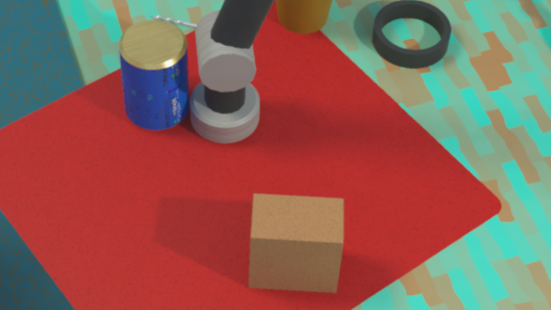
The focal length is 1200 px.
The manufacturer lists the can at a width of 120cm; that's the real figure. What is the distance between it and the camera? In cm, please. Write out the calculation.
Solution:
120cm can't be right, so I'll go by the picture.
Actual size: about 7.2 cm
Endpoints: (122, 76), (188, 74)
Apparent size = sqrt((188 - 122)^2 + (76 - 74)^2) = 66 px
Depth = focal length * actual size / apparent size = 1200 * 7.2 / 66 = 130.9 cm
